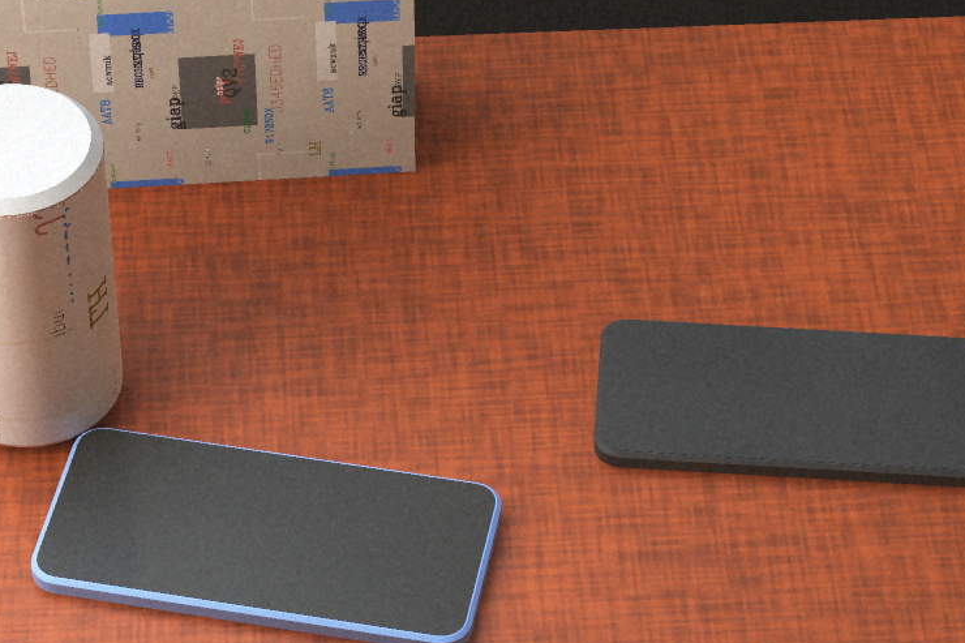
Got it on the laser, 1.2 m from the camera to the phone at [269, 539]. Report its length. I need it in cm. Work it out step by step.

Depth = 120.0 cm (your figure)
Edges: (51, 505), (487, 572)
Apparent size = √((487 - 51)² + (572 - 505)²) = 441 px
Focal length ≈ 3740 px
Physical size = depth × apparent size / focal length = 120.0 × 441 / 3740 = 14.1 cm
